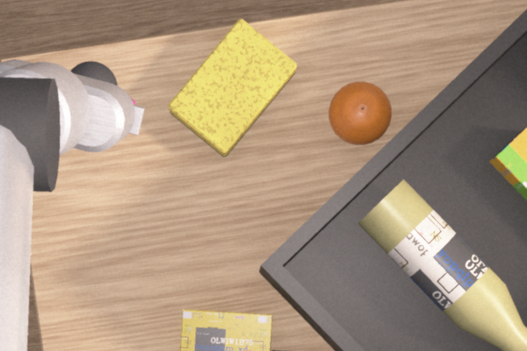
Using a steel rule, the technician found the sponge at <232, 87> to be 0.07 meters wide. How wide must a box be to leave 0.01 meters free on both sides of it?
0.09 meters

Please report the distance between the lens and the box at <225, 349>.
around 1.3 meters

